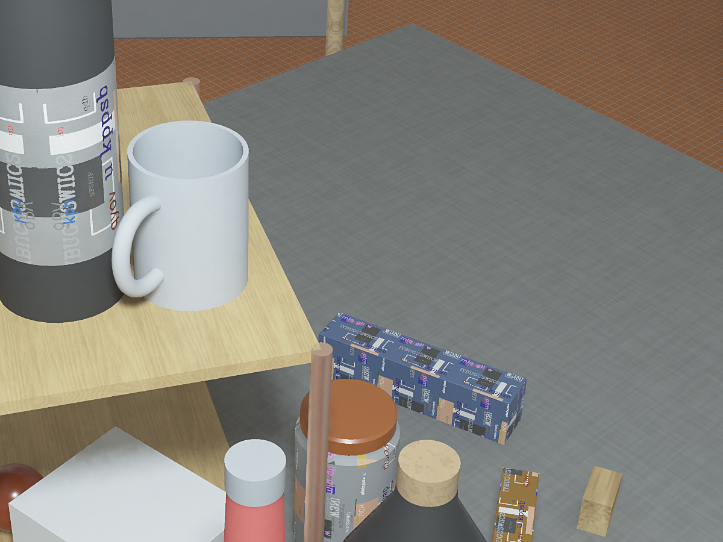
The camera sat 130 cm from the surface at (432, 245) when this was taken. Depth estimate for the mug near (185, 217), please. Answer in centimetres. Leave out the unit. 73.1
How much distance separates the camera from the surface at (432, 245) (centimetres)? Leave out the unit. 130
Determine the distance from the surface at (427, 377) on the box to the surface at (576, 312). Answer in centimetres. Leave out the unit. 20.4
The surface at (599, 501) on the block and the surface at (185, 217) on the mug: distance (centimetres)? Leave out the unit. 41.6
